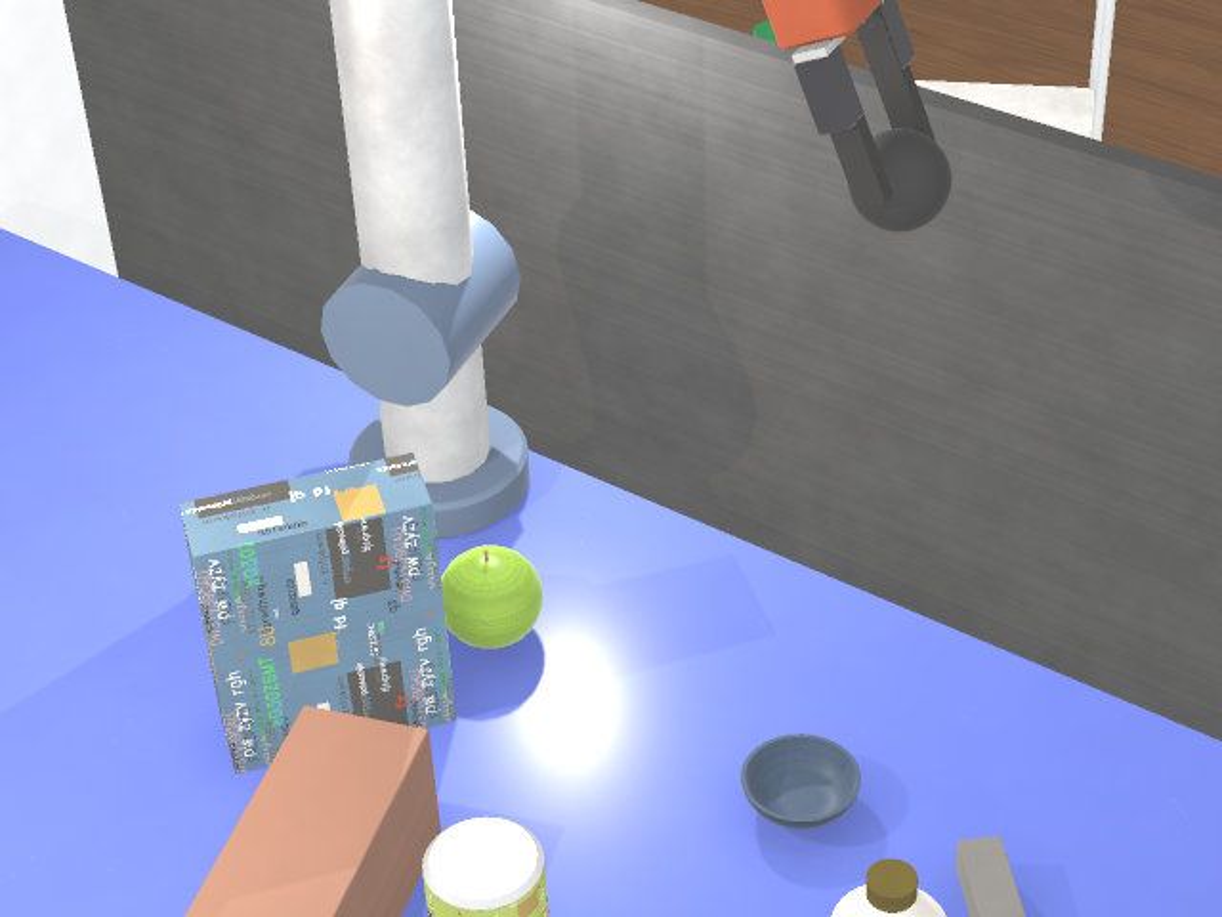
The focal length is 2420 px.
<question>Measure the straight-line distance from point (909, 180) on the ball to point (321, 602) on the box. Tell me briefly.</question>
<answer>Around 0.47 meters, point to point.</answer>
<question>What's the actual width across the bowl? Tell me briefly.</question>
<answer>The bowl: about 0.08 meters.</answer>
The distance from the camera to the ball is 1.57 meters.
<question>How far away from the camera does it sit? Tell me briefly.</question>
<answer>The depth is 1.57 meters.</answer>
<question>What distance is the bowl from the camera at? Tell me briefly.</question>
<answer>Depth: 1.69 meters.</answer>
